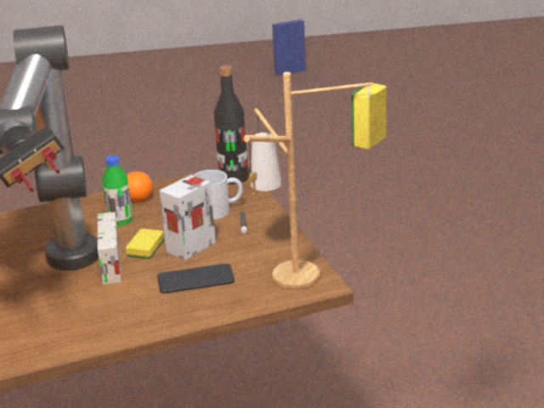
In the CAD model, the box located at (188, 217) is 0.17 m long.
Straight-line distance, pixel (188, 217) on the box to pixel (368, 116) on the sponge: 0.47 m.
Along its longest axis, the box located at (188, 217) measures 0.17 m.
